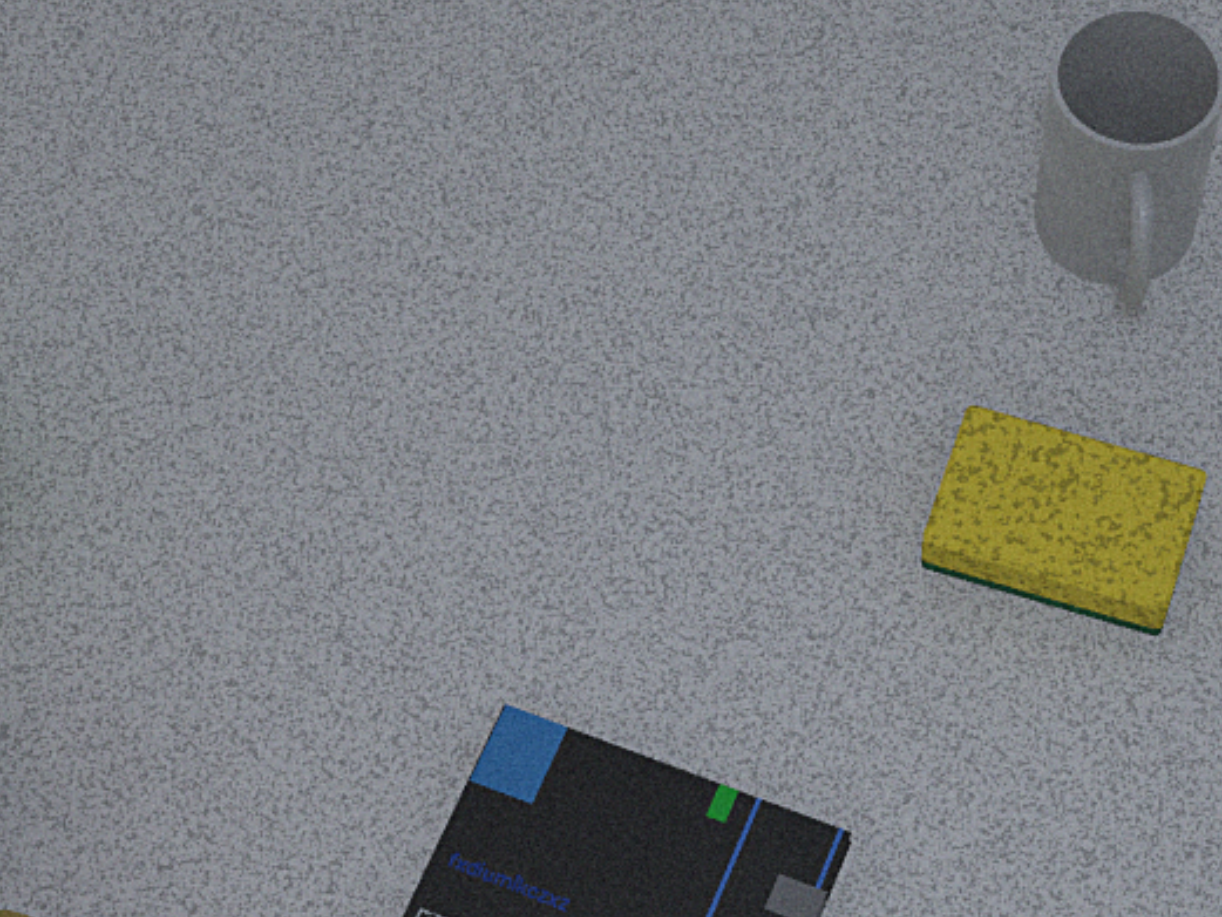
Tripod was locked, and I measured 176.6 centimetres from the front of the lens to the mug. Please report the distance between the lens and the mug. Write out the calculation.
Distance ≈ 176.6 cm (your figure)
So the depth is 176.6 cm.
